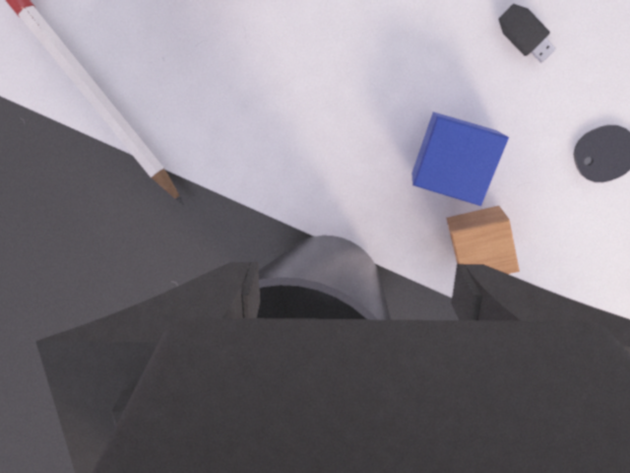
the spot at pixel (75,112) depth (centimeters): 25.6
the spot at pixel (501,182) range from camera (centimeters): 22.7
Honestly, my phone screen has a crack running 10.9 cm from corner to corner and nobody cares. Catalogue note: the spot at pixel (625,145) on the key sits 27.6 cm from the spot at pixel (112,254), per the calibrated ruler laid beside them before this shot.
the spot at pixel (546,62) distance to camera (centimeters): 20.7
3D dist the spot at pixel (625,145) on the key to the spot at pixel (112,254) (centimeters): 27.6
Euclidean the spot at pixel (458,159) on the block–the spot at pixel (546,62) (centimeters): 6.3
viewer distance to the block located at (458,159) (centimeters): 19.7
